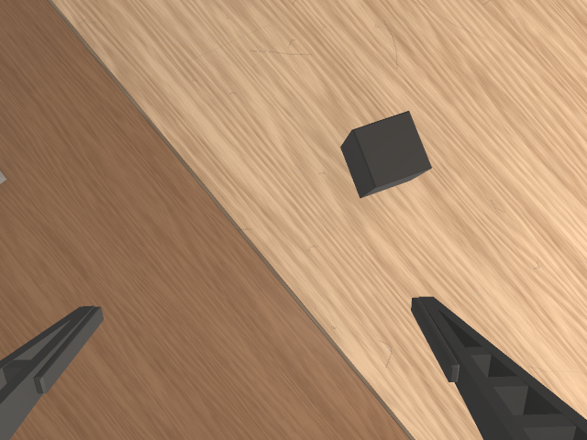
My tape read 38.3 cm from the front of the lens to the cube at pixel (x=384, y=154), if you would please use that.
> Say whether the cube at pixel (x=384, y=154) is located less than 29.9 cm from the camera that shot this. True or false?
False.
